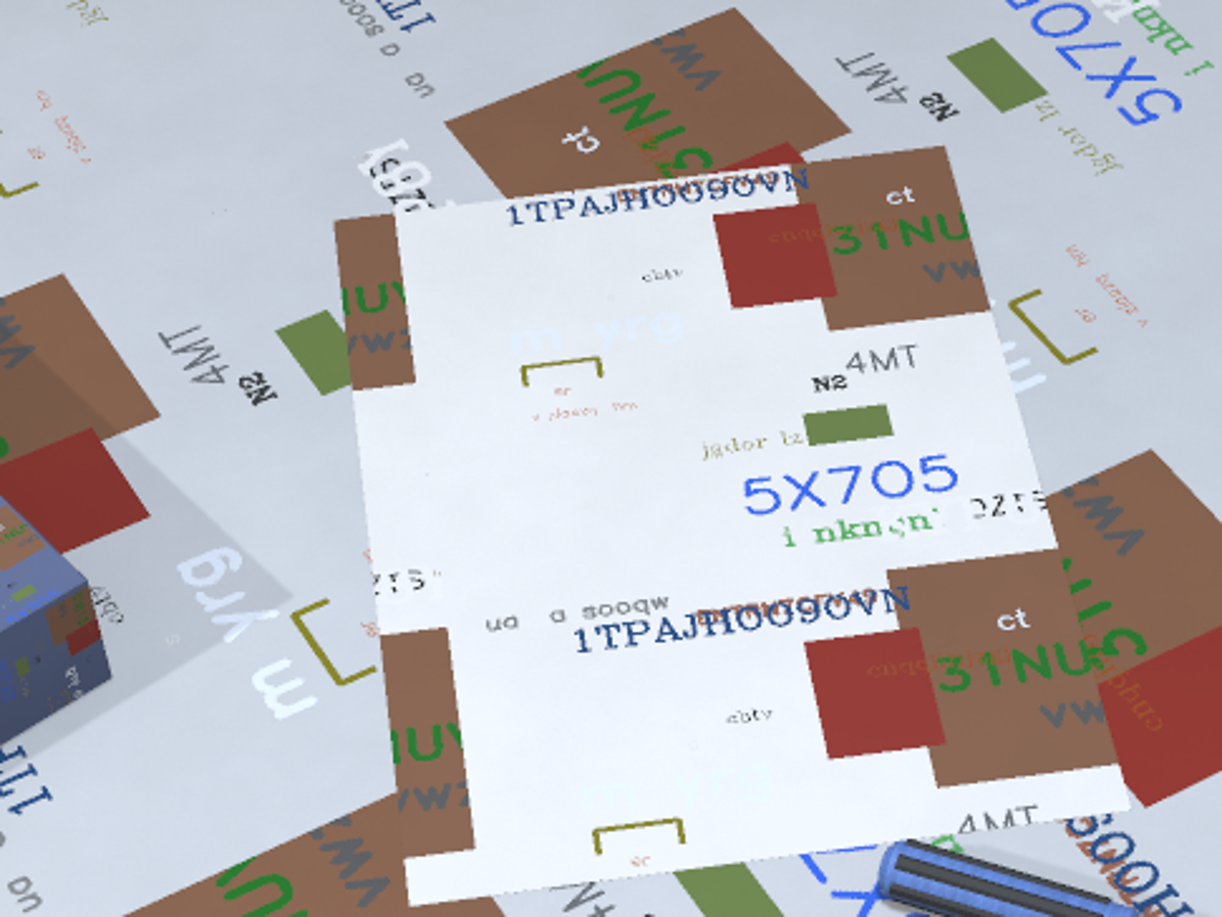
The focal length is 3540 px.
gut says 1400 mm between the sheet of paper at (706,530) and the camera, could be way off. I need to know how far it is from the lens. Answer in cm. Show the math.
Real size ≈ 20.9 cm
Opposite edges: (371, 563), (1036, 475)
Size in the image = √((1036 − 371)² + (563 − 475)²) = 671 px
Distance from the camera = focal length × real size ÷ size in the image = 3540 × 20.9 ÷ 671 = 110.3 cm
